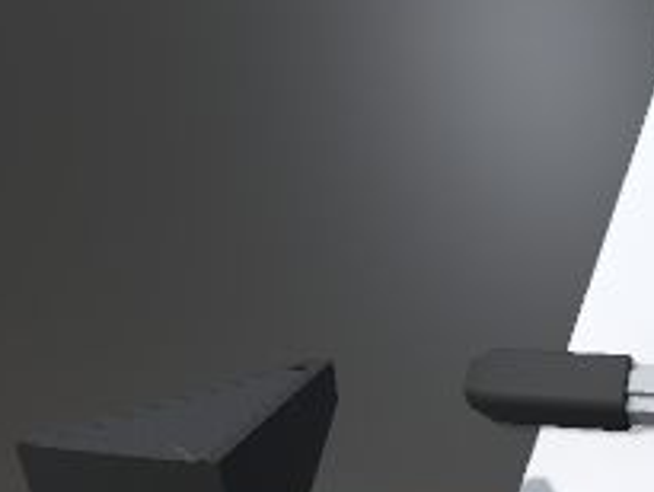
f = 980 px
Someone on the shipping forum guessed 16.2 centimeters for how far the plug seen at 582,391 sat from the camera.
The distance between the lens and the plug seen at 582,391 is 19.5 centimeters.
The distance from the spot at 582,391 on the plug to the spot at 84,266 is 16.7 centimeters.
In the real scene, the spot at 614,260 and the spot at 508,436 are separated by 5.2 centimeters, point to point.
